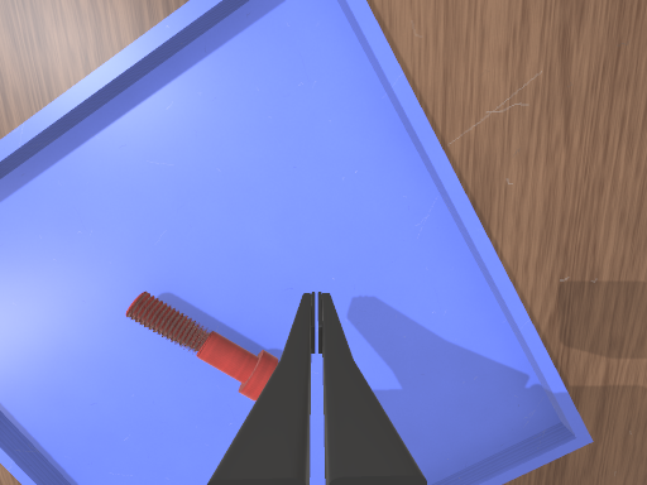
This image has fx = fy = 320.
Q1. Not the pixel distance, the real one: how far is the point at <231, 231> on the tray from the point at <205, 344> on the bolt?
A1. That's roughly 0.045 m.

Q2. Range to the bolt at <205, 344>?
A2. Its depth is about 0.125 m.

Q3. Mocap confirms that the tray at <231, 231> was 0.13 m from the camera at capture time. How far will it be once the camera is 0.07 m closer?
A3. It works out to 0.06 m.

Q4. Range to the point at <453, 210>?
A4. That's 0.123 m.

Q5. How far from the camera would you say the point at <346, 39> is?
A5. The camera is 0.115 m from the point at <346, 39>.

